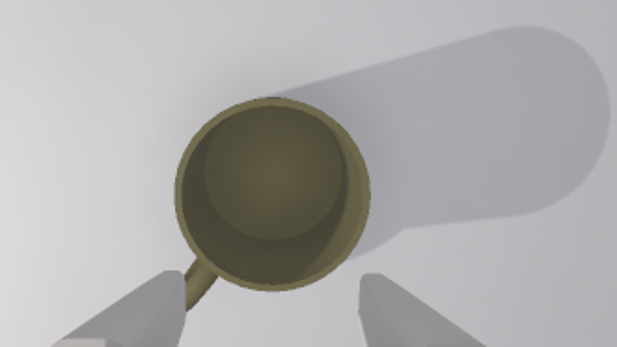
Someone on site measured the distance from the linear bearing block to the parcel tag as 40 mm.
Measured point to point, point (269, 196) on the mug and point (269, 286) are 78 mm apart.
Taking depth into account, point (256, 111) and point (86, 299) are 144 mm apart.
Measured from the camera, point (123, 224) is 303 mm away.
